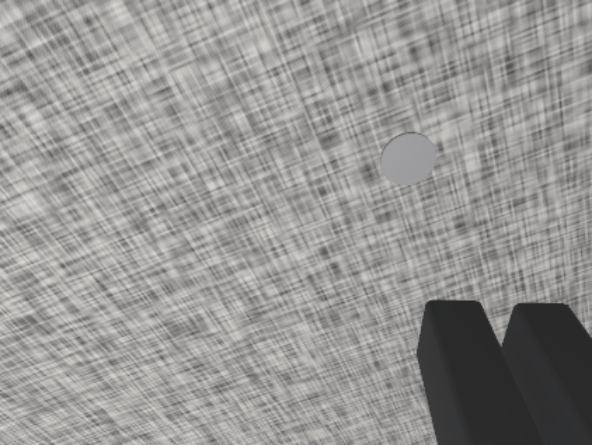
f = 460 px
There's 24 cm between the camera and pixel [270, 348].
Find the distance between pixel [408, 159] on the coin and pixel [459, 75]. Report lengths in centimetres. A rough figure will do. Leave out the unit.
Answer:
4
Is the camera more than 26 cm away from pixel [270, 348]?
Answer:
No.
